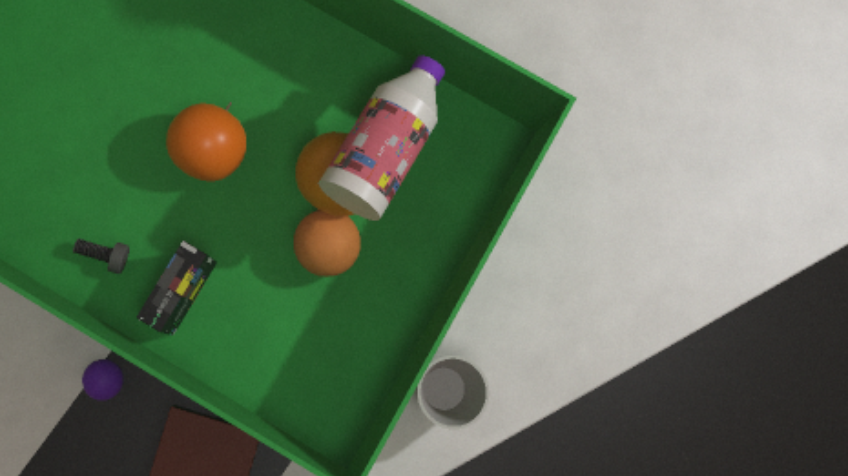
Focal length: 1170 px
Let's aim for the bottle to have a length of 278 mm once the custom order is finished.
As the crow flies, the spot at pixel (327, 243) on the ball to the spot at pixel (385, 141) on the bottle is 142 mm.
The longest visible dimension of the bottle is 159 mm.
